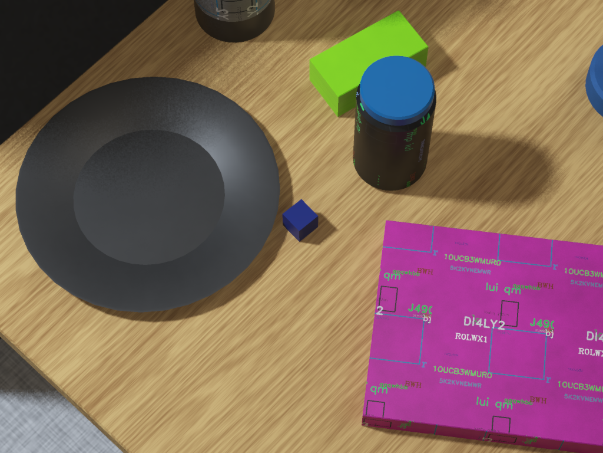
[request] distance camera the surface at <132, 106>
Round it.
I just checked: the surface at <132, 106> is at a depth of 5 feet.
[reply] 5 feet
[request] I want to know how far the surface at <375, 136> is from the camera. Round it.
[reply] 5 feet
